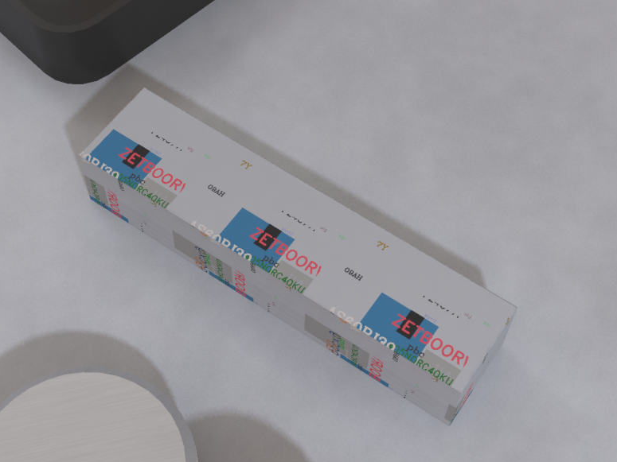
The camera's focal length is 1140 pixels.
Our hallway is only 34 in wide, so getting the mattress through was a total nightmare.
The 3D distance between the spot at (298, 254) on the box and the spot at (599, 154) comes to 6.5 in.
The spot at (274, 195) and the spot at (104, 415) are 4.5 in apart.
